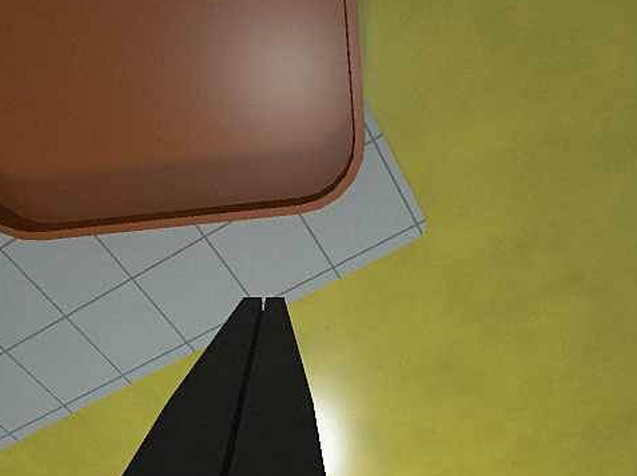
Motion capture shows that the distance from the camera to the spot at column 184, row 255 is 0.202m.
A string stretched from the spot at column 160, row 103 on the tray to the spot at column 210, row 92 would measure 0.023m.
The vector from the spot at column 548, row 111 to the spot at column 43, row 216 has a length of 0.242m.
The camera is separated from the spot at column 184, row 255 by 0.202m.
